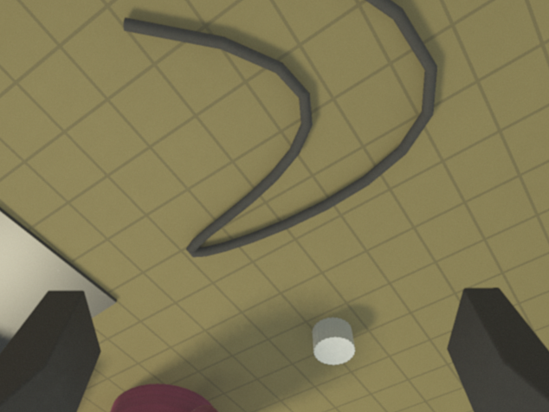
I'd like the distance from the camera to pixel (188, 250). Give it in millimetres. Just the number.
228
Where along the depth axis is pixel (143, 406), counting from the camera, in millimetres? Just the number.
278
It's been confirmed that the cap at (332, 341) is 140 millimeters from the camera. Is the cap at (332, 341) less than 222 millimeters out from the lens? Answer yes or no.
yes
